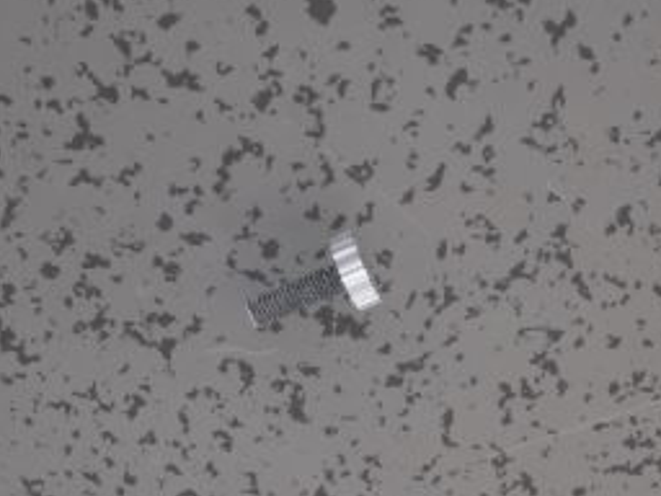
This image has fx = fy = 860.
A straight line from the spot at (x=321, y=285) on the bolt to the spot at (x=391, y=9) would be 6.5 cm long.
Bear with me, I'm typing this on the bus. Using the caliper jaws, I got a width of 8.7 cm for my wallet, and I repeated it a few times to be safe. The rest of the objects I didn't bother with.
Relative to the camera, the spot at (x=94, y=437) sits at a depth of 23.4 cm.
